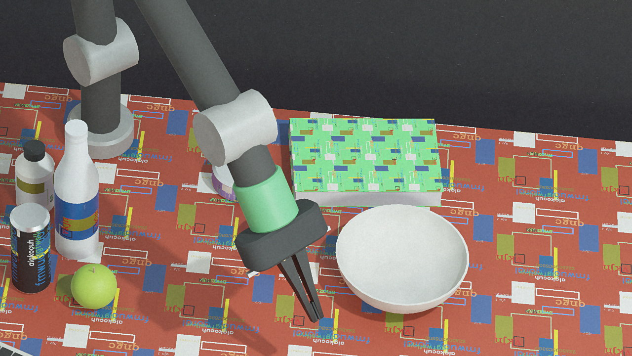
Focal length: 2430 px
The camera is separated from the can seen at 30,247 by 3.2 meters.
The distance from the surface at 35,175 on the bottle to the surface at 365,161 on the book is 0.5 meters.
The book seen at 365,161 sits 3.5 meters from the camera.
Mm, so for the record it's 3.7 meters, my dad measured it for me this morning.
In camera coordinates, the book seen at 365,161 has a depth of 3.7 meters.
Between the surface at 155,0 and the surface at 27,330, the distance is 0.5 meters.
